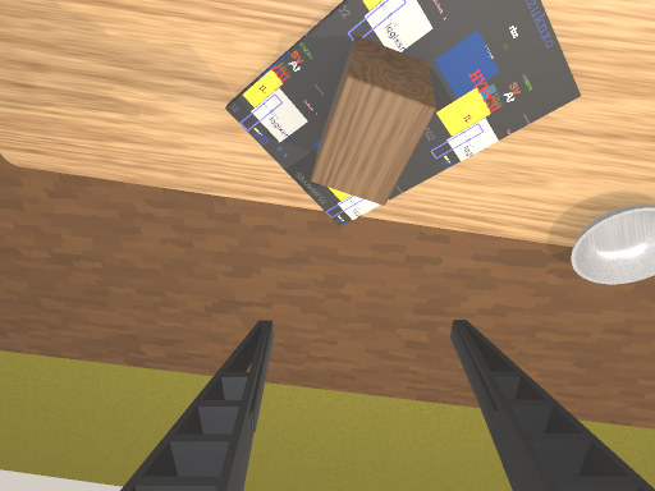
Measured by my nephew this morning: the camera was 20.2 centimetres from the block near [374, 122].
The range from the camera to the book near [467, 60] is 23.7 centimetres.
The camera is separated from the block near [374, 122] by 20.2 centimetres.
